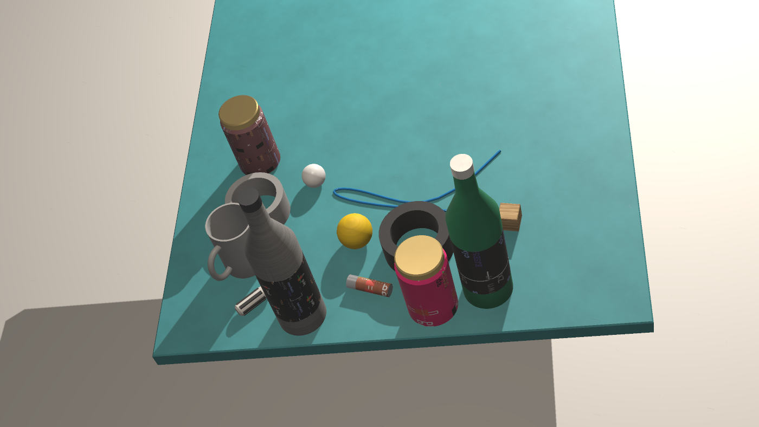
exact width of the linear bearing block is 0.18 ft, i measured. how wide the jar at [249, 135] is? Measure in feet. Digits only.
0.2
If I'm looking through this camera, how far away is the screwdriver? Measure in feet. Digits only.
5.9
